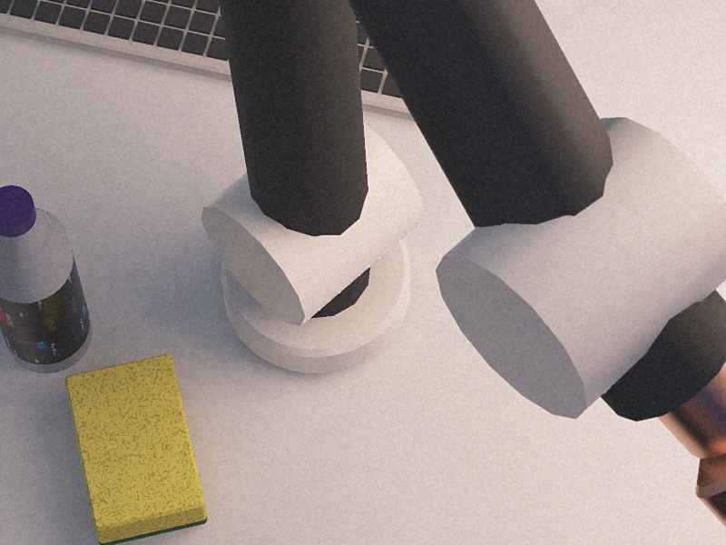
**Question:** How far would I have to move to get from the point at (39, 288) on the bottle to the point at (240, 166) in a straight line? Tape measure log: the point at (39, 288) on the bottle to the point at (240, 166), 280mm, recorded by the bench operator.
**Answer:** The 3D distance between the point at (39, 288) on the bottle and the point at (240, 166) comes to 280mm.

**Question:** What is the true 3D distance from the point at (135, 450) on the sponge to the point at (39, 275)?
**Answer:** Measured in 3D, the distance from the point at (135, 450) on the sponge to the point at (39, 275) is 166mm.

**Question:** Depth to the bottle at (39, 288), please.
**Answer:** The range from the camera to the bottle at (39, 288) is 1697mm.

